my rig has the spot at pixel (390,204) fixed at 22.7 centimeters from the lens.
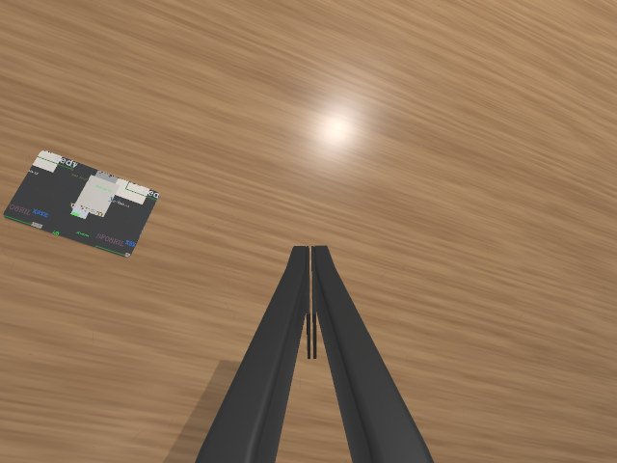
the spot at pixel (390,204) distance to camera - 22.7 centimeters
